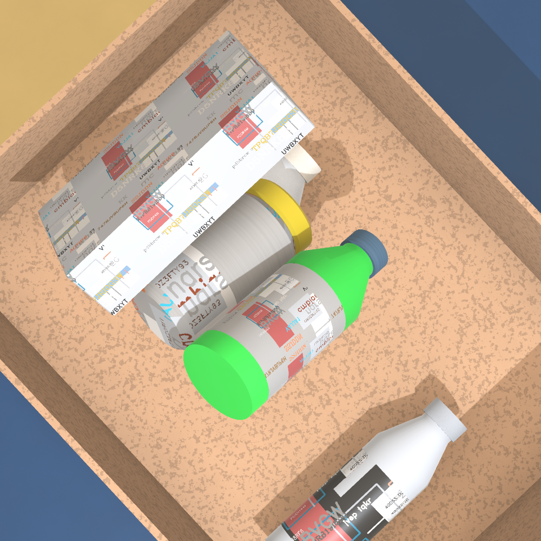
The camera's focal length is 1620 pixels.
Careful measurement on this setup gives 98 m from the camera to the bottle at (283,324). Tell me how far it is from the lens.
About 97.5 cm, going by the photo. Is 98 m a typo?

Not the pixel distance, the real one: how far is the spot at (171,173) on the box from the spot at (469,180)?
Just about 21 cm.

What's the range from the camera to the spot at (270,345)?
I'd estimate 96.7 cm.

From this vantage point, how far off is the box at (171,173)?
I'd estimate 96.2 cm.

